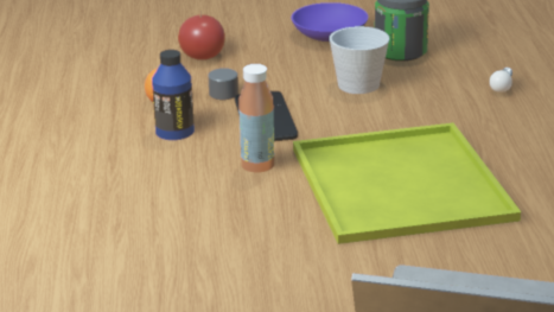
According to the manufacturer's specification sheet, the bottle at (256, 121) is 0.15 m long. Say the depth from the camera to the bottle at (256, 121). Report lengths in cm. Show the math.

Real span = 15.0 cm (as stated)
Edges: (254, 64), (258, 171)
Apparent span = √((258 − 254)² + (171 − 64)²) = 107 px
Focal length ≈ 1240 px
Distance = focal length × real span / apparent span = 1240 × 15.0 / 107 = 173.8 cm
